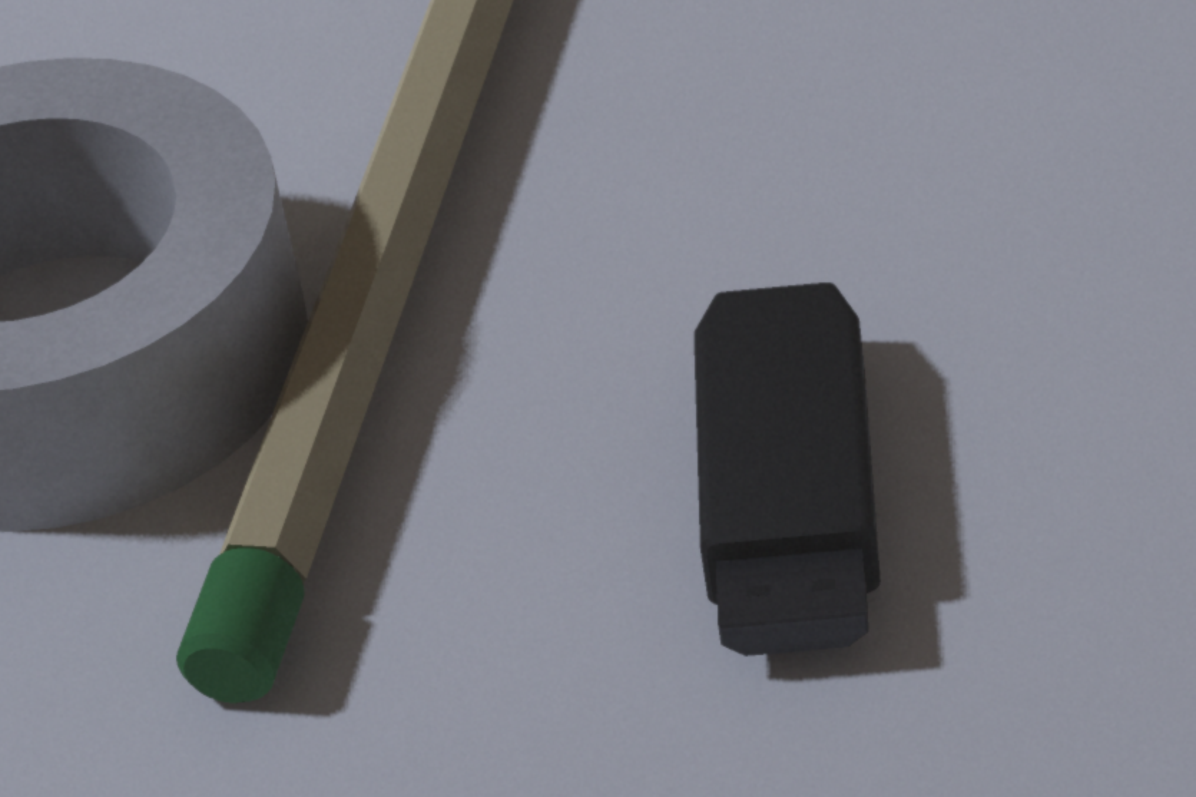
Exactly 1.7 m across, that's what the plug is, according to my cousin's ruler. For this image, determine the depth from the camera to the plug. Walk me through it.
1.7 m can't be right, so I'll go by the picture.
True size ≈ 1.7 cm
Opposite edges: (698, 475), (872, 462)
Size in the image = √((872 - 698)² + (475 - 462)²) = 174 px
Focal length ≈ 4000 px
Distance = focal length · true size / size in the image = 4000 · 1.7 / 174 = 39.1 cm
